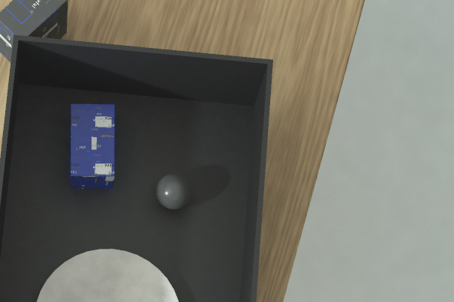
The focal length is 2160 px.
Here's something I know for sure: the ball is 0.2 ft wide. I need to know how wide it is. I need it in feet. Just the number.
0.2
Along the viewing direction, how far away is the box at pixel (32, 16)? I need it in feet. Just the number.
12.4
